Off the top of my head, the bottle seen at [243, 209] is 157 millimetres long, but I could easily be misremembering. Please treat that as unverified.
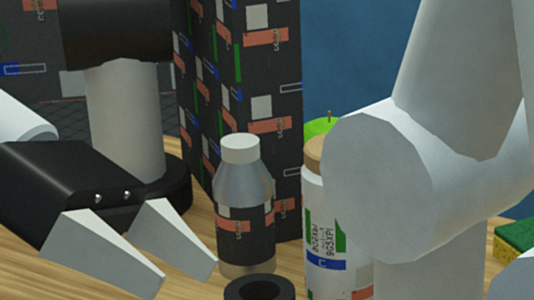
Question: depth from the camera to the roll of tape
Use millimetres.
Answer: 859 millimetres.

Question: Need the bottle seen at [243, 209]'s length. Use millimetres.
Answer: Somewhere around 114 millimetres.

